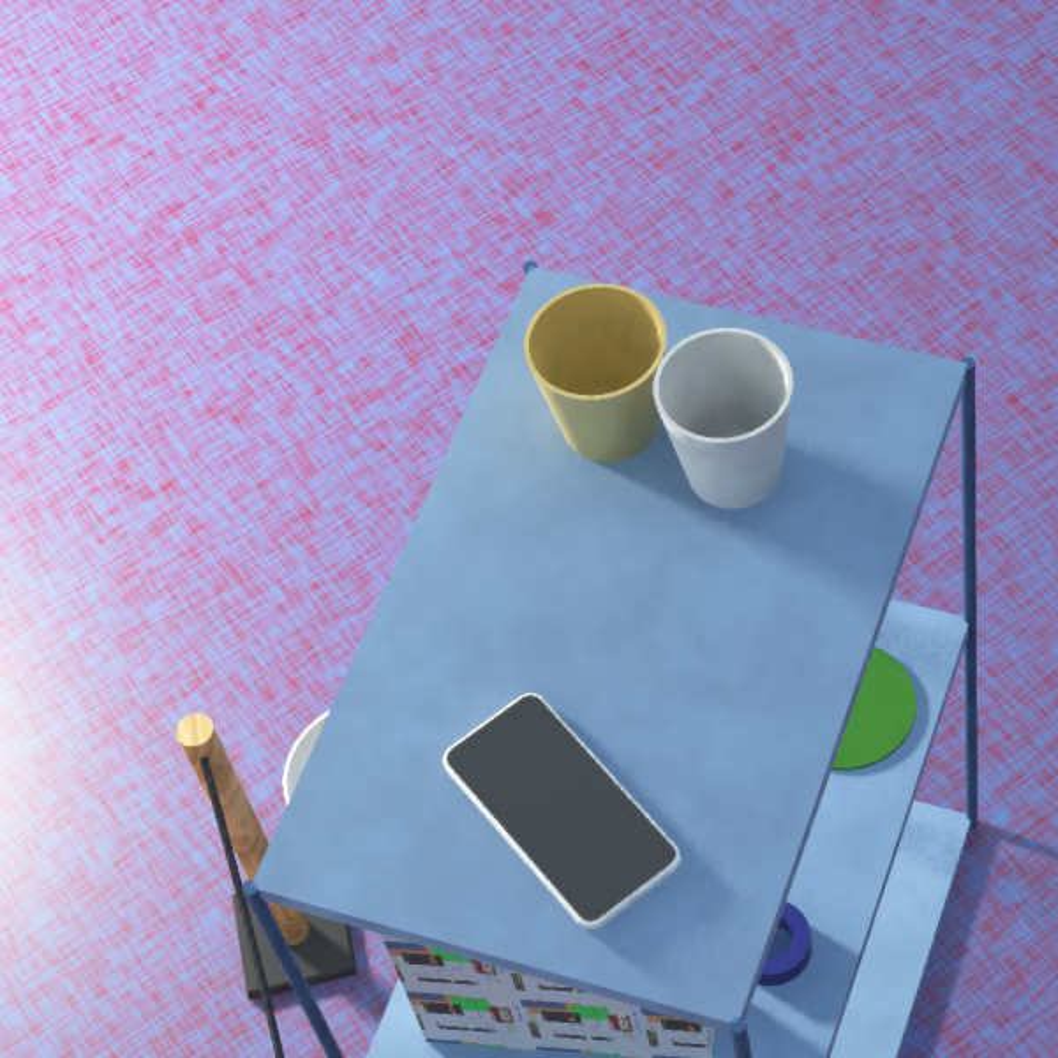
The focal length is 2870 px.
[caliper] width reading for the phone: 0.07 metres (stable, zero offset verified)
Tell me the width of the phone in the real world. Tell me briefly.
0.07 metres wide.
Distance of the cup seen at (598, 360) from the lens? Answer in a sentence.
That's 1.78 metres.
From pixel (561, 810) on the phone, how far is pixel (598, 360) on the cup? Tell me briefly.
Straight line: 0.3 metres.
